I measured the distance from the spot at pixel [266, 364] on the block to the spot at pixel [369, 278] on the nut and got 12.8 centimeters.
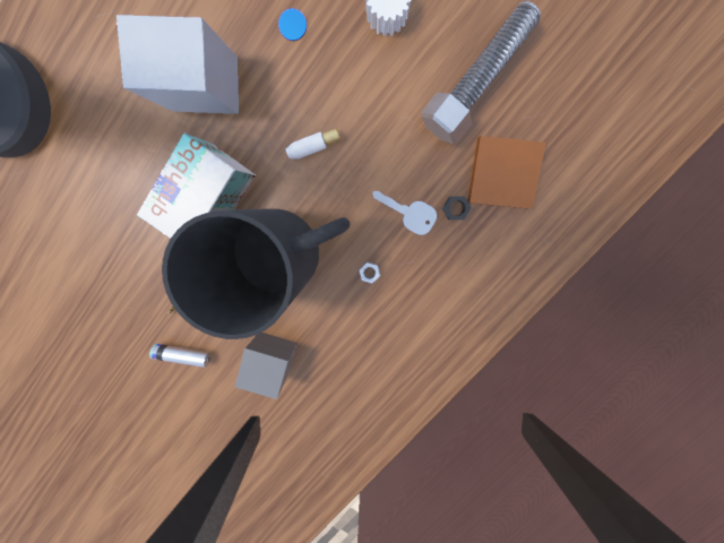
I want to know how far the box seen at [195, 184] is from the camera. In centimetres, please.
approximately 27 centimeters

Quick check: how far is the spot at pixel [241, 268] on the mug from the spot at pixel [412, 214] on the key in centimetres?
approximately 17.9 centimeters

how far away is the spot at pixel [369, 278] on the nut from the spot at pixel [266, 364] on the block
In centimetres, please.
12.8 centimeters

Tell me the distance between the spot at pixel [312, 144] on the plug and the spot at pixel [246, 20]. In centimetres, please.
approximately 12.2 centimeters

